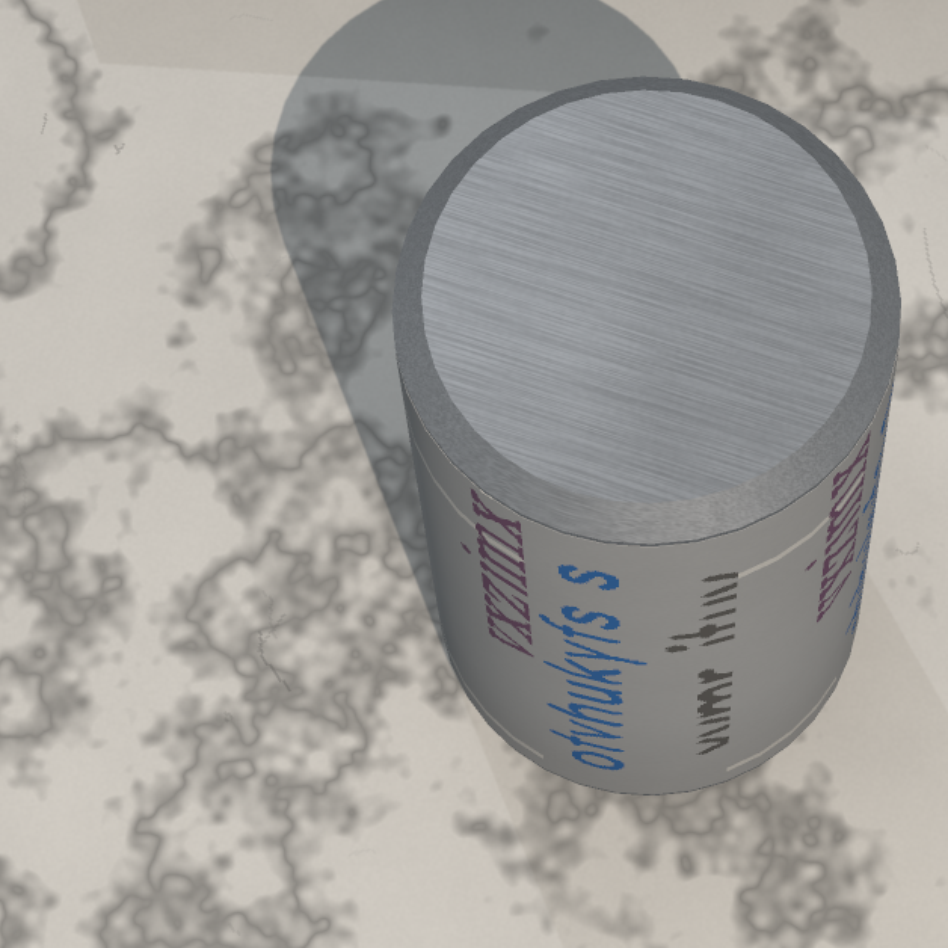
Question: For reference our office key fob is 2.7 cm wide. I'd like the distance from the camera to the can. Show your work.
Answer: Physical span ≈ 6.2 cm
Endpoints: (409, 436), (885, 436)
Span in the image = 885 - 409 = 476 px
Focal length ≈ 3860 px
Distance = focal length * physical span / span in the image = 3860 * 6.2 / 476 = 50.3 cm
